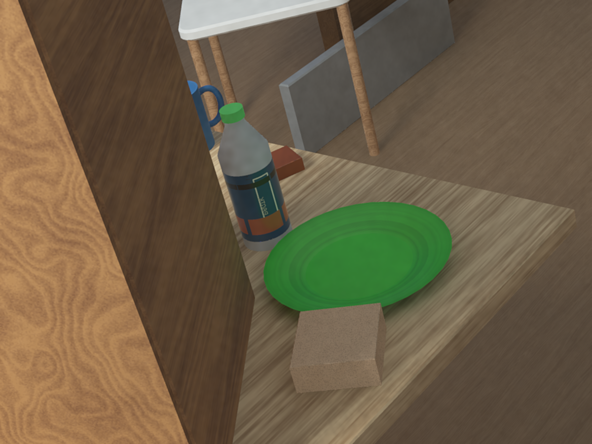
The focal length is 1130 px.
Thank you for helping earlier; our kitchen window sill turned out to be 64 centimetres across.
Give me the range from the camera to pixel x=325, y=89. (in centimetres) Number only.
304.5
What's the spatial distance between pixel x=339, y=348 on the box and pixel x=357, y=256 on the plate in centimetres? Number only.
22.1
